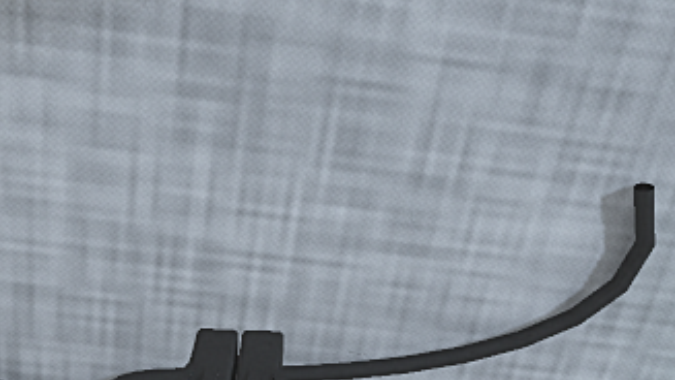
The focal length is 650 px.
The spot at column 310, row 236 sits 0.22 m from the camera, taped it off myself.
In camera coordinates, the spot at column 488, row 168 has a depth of 0.21 m.
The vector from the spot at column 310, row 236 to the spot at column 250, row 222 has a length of 0.02 m.
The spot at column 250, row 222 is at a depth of 0.22 m.
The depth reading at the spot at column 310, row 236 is 0.22 m.
